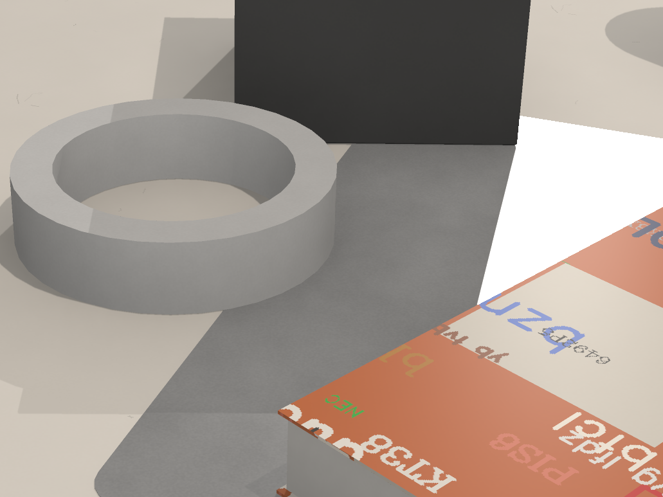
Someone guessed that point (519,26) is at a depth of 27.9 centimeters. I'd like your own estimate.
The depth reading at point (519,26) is 55.6 centimeters.
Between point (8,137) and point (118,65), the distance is 7.6 centimeters.
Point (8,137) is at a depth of 57.3 centimeters.
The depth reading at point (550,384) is 39.9 centimeters.
